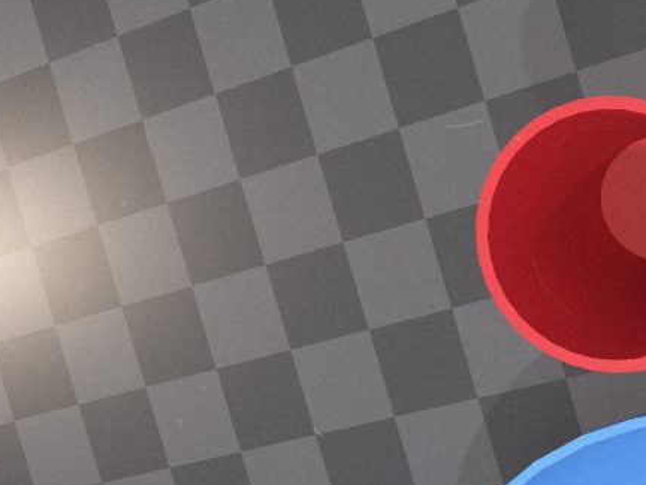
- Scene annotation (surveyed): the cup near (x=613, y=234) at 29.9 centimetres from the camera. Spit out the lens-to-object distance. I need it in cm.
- 29.9 centimetres
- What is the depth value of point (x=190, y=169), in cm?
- 35.5 centimetres
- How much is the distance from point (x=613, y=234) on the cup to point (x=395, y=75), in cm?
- 7.8 centimetres
